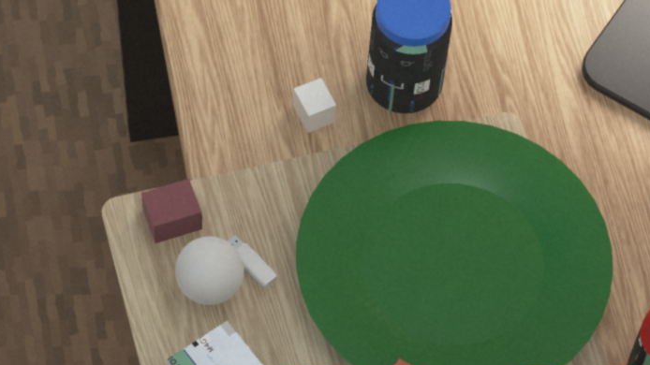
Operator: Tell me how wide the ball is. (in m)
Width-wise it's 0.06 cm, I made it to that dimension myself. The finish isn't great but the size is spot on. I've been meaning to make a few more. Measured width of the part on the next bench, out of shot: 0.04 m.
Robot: I think there's been a mix-up: it looks like 0.06 m, not 0.06 cm.
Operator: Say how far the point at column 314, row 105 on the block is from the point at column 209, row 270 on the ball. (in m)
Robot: Roughly 0.2 m
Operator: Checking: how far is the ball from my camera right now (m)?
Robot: Roughly 1.76 m
